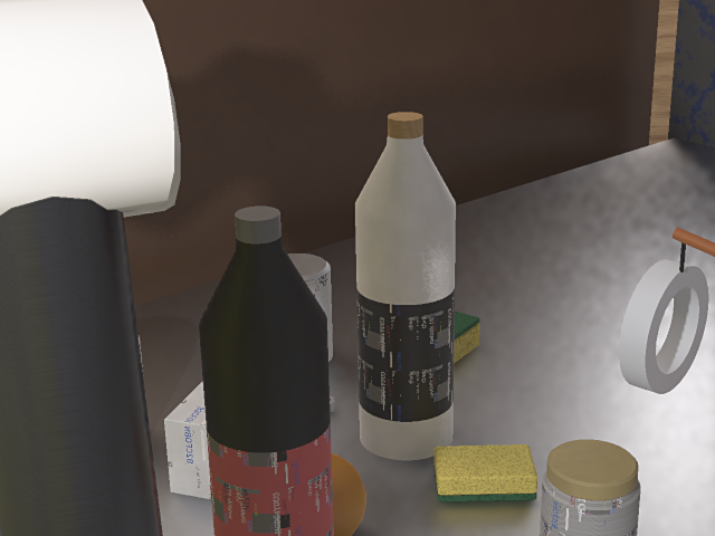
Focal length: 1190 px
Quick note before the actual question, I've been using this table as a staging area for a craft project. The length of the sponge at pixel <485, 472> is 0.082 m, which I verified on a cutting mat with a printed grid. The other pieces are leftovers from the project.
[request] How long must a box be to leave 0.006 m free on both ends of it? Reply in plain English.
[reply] Going by the figure you gave, it's 0.094 m.
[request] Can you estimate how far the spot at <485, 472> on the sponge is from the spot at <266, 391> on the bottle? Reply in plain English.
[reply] Straight line: 0.289 m.
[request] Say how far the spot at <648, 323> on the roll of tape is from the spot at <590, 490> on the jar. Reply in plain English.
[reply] Straight line: 0.151 m.
